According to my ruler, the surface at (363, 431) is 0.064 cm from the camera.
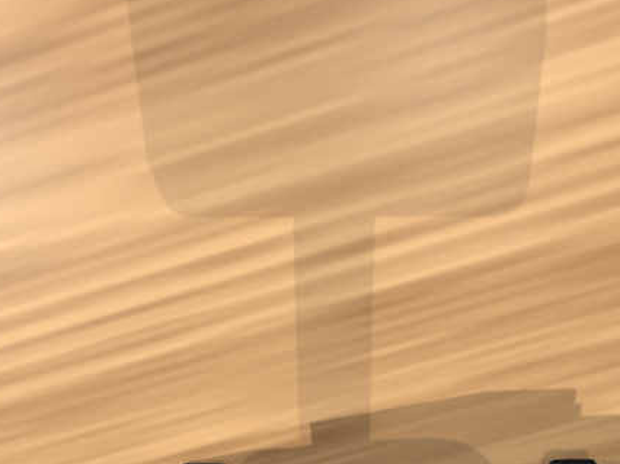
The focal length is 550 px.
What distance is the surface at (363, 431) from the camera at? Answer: It looks closer to 11.6 cm, so I'd double-check that 0.064 cm.
